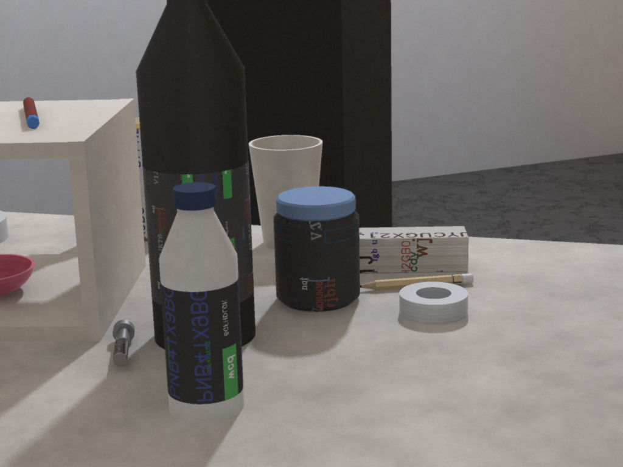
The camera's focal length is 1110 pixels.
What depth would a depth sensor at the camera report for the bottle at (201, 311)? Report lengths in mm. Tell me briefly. I'd say 778 mm.
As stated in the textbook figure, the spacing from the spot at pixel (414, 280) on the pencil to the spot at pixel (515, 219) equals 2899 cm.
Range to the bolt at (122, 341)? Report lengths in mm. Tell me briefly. Its depth is about 919 mm.
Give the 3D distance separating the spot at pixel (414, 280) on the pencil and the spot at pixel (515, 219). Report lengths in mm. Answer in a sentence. About 2899 mm, going by the photo. Is 2899 cm a typo?
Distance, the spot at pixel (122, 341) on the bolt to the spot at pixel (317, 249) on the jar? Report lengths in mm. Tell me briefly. It's about 194 mm.
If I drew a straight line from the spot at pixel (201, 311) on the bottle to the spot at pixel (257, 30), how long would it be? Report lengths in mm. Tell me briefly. Close to 1776 mm.
